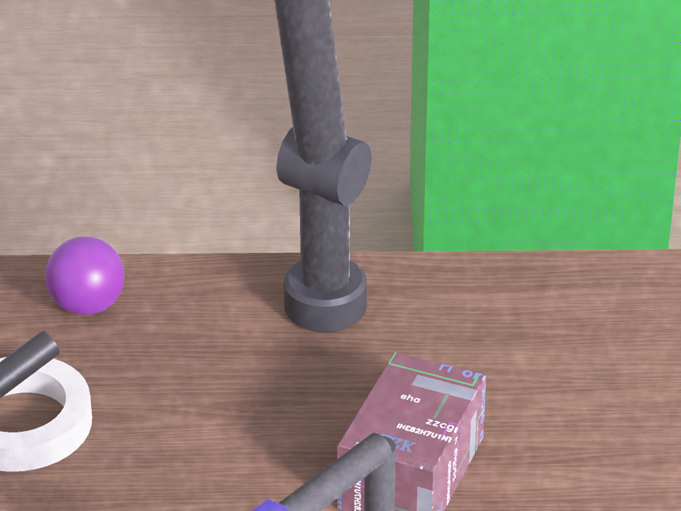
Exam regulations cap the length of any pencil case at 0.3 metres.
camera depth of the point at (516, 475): 1.7 metres.
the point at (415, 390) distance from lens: 1.7 metres.
